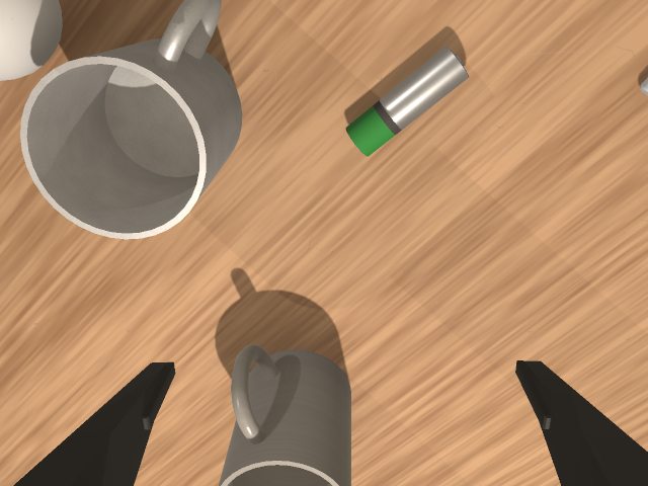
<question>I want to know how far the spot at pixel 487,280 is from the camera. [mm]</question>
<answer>374</answer>
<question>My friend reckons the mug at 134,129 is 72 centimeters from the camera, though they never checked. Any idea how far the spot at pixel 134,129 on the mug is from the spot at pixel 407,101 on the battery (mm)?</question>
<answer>160</answer>
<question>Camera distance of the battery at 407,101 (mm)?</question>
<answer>309</answer>
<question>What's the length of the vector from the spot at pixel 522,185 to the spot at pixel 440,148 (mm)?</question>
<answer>56</answer>
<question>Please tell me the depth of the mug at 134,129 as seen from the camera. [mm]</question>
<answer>339</answer>
